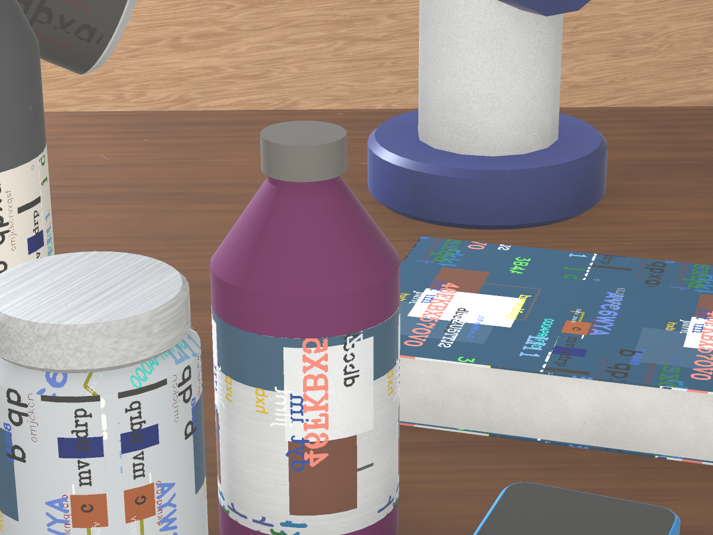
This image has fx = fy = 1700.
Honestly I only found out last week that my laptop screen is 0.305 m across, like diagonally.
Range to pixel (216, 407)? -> around 0.619 m
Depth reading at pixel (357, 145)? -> around 1.101 m
